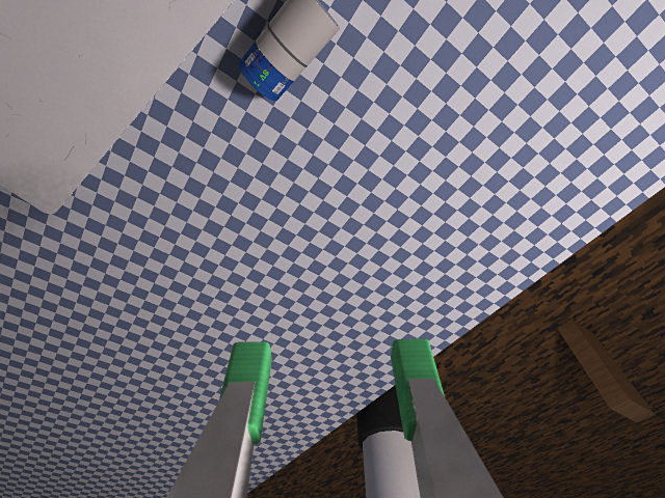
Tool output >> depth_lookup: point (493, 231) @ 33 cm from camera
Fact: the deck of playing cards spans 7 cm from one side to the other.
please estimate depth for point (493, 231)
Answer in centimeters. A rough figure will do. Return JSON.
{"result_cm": 33}
